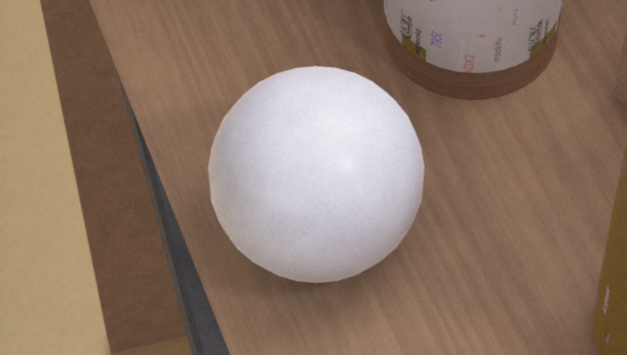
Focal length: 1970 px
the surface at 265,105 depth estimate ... 588 millimetres.
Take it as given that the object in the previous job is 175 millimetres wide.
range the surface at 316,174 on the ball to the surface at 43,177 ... 1113 millimetres.
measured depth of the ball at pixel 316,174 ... 576 millimetres.
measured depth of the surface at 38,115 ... 1703 millimetres.
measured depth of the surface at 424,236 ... 636 millimetres.
